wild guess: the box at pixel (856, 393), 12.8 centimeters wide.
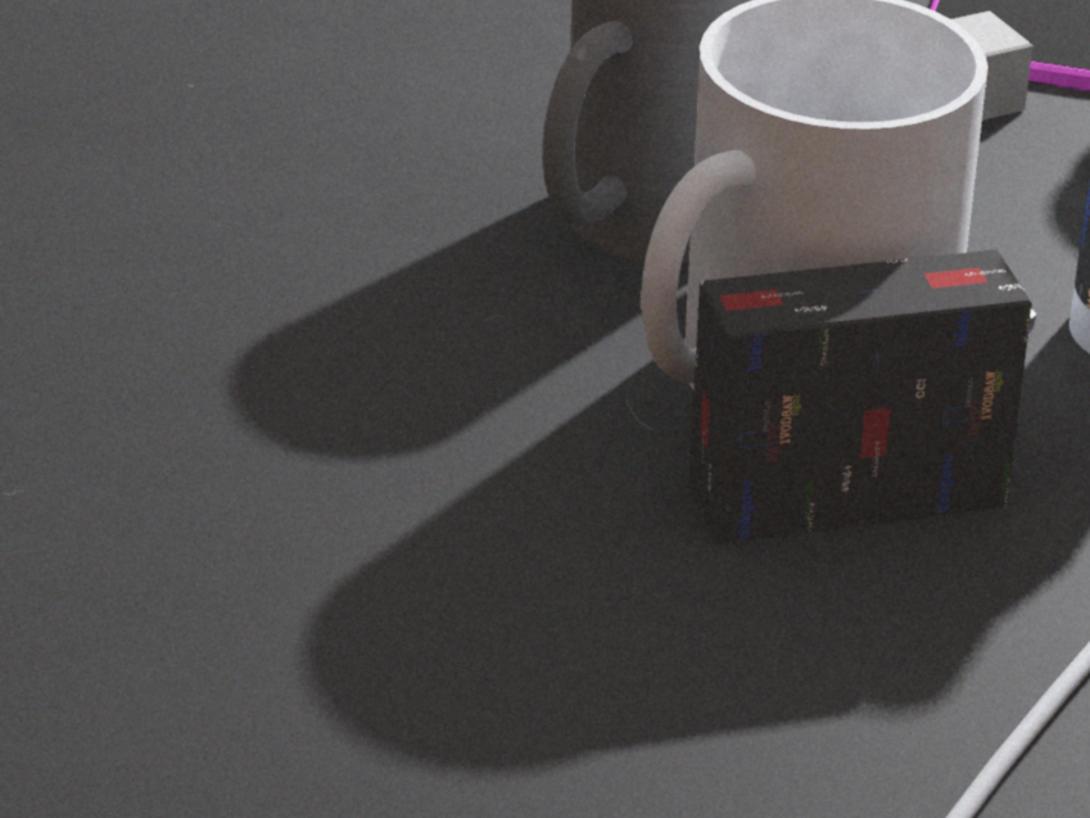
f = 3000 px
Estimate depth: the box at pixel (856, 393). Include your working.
Real size ≈ 9.3 cm
Opposite edges: (692, 414), (1022, 378)
Size in pixels = sqrt((1022 - 692)^2 + (414 - 378)^2) = 332 px
Depth = focal length * real size / size in pixels = 3000 * 9.3 / 332 = 84.0 cm
